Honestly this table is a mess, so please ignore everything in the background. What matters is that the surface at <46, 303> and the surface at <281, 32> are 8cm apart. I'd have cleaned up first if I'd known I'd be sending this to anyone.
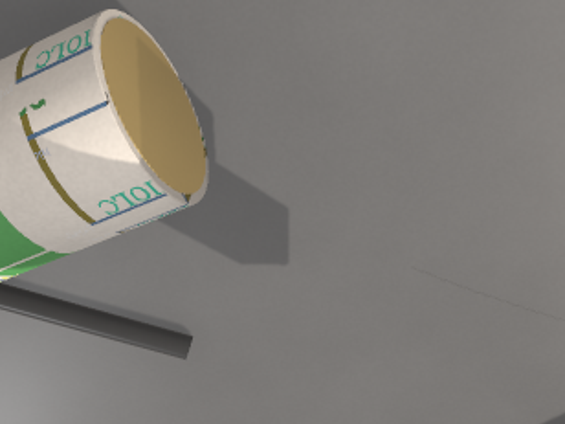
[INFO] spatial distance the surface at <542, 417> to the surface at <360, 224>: 7cm
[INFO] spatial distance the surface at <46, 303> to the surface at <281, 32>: 8cm
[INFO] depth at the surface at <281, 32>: 14cm
